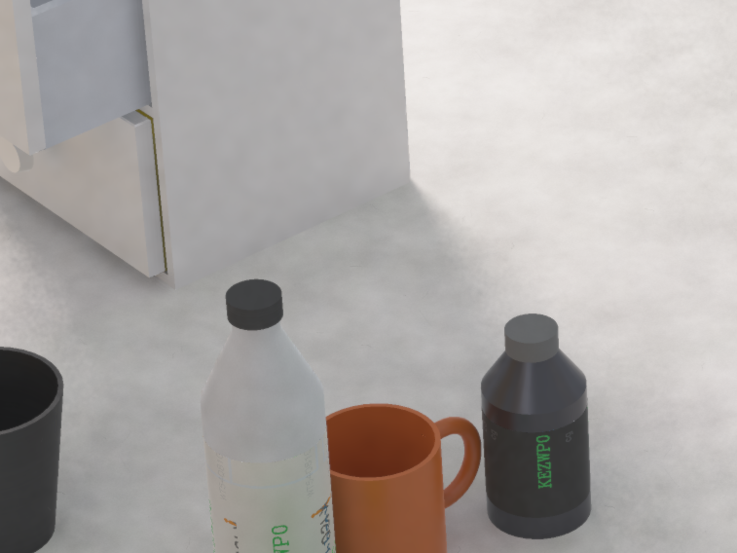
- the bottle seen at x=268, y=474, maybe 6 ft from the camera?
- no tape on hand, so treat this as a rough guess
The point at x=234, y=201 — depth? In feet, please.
9 ft, roughly.

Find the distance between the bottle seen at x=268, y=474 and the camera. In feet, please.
Estimated at 8 ft.

